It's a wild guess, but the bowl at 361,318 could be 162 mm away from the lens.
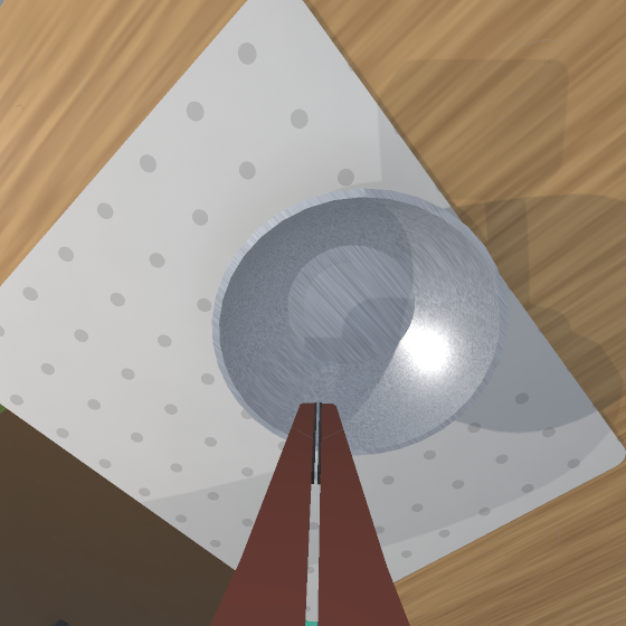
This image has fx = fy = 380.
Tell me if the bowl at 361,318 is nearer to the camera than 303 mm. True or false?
True
